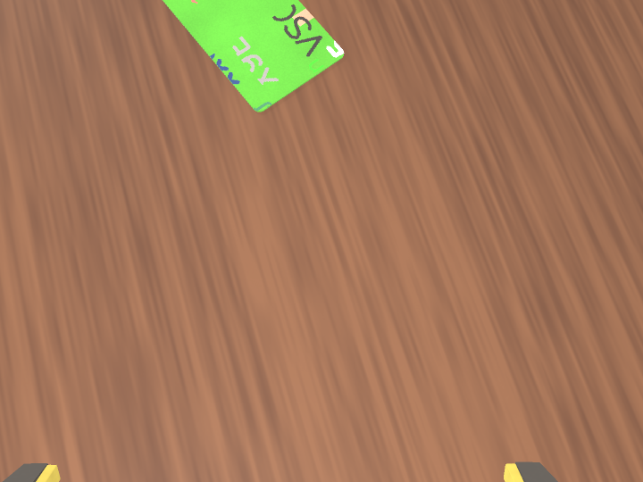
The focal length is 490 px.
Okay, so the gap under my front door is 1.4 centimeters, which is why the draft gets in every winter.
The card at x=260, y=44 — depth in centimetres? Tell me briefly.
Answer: The card at x=260, y=44 is at a depth of 23.6 centimetres.
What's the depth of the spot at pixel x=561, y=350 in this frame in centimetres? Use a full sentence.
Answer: The distance from the camera to the spot at pixel x=561, y=350 is 21.2 centimetres.
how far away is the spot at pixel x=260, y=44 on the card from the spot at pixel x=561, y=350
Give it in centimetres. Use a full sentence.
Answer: As the crow flies, the spot at pixel x=260, y=44 on the card to the spot at pixel x=561, y=350 is 19.7 centimetres.
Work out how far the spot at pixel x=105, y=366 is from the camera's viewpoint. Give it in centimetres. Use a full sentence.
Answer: The range from the camera to the spot at pixel x=105, y=366 is 19.6 centimetres.
